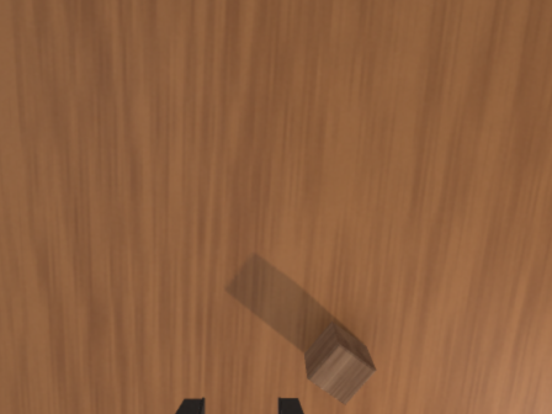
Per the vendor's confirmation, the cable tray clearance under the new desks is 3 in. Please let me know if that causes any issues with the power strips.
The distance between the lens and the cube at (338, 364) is 10 in.
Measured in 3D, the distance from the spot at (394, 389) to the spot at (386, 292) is 3 in.
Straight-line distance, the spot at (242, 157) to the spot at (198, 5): 3 in.
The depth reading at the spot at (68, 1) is 9 in.
